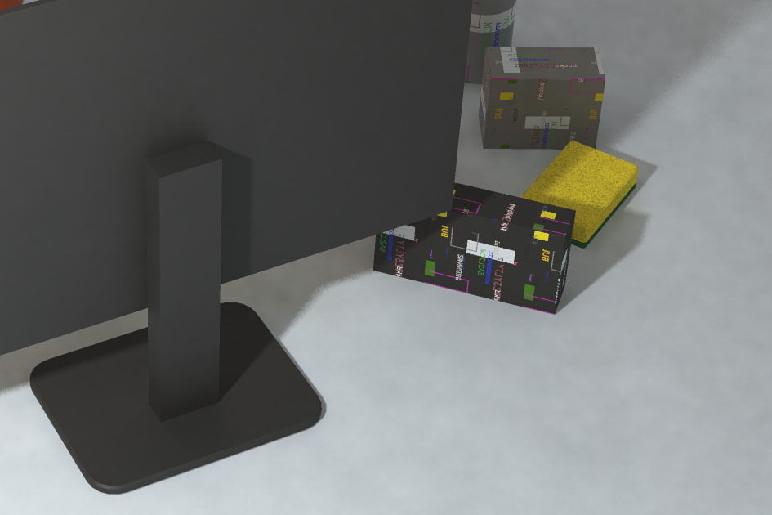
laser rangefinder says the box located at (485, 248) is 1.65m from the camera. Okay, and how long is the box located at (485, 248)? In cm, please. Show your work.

Depth ~ 165.0 cm (from the question)
Edge pixels: (408, 224), (568, 263)
Apparent size = sqrt((568 - 408)**2 + (263 - 224)**2) = 165 px
Focal length ~ 2260 px
Actual size = depth * apparent size / focal length = 165.0 * 165 / 2260 = 12.0 cm
